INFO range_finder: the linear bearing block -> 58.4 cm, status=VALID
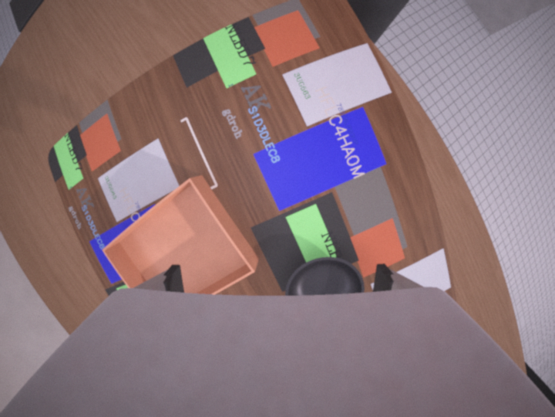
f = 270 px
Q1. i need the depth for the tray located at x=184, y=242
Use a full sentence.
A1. The distance between the lens and the tray located at x=184, y=242 is 28.1 cm.

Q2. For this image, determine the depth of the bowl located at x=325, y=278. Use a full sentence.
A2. The camera is separated from the bowl located at x=325, y=278 by 28.1 cm.

